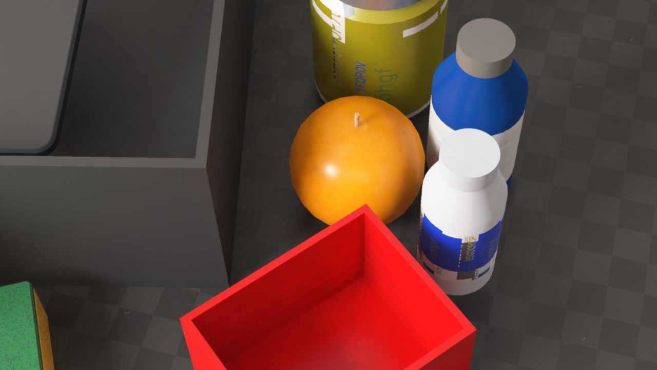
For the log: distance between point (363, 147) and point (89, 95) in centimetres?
20.6
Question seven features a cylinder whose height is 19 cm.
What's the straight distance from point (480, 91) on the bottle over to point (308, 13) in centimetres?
20.3
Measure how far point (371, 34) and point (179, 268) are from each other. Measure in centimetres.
16.8
